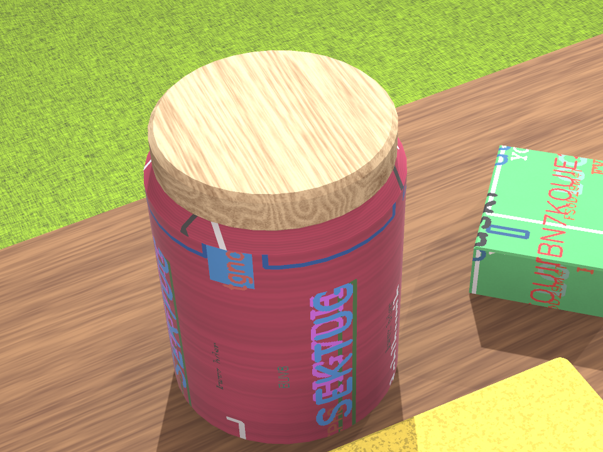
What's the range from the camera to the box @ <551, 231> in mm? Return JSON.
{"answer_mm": 452}
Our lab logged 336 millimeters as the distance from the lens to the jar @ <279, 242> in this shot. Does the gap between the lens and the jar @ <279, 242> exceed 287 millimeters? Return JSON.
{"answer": true}
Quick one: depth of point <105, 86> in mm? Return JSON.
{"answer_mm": 2130}
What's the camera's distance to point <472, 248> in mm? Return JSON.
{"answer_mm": 485}
